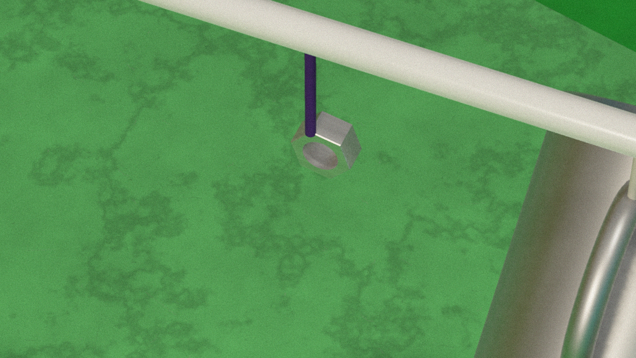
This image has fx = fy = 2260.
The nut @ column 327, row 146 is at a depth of 75cm.
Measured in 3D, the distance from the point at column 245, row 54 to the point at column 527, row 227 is 49cm.
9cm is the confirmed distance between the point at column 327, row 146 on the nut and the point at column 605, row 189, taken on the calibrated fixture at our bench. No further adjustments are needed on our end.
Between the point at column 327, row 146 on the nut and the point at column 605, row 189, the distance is 9cm.
